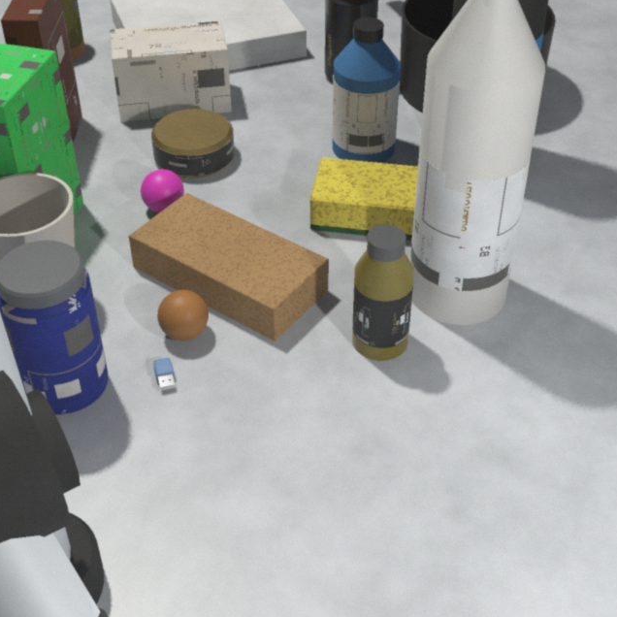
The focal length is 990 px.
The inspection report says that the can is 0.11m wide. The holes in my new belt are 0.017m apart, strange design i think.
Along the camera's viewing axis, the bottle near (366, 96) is 1.33m out.
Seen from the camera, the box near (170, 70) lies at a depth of 1.44m.
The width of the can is 0.11m.
